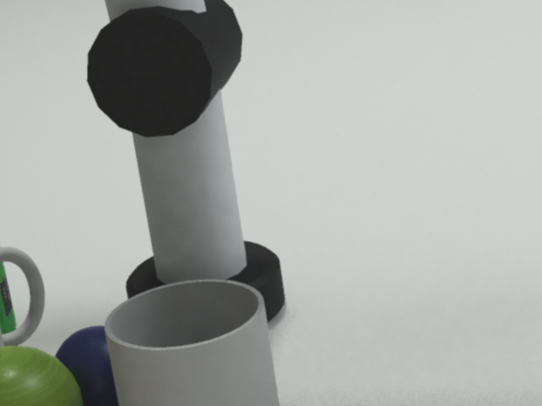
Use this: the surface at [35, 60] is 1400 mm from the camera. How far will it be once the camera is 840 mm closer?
560 mm
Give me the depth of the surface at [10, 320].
745 mm
